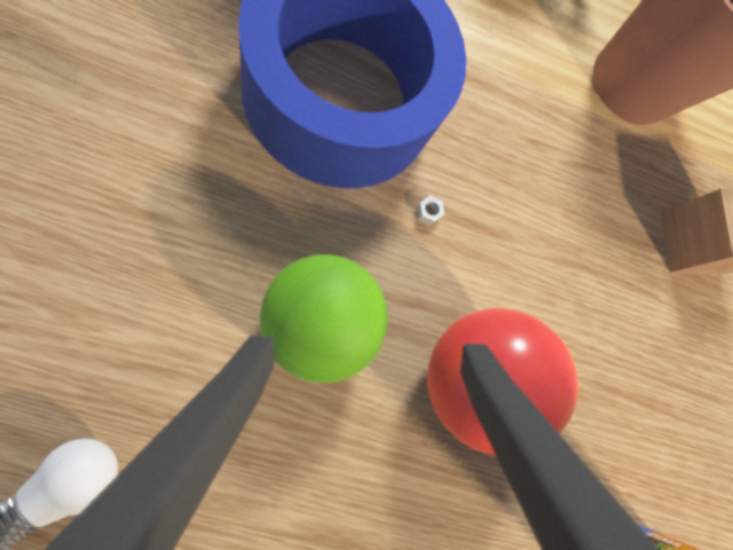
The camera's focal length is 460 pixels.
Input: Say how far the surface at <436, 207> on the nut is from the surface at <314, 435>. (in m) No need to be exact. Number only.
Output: 0.14
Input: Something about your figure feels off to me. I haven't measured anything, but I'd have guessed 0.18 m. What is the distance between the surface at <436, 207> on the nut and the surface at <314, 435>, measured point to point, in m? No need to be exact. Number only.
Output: 0.14
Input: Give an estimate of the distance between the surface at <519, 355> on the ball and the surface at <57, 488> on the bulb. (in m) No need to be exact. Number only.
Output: 0.18
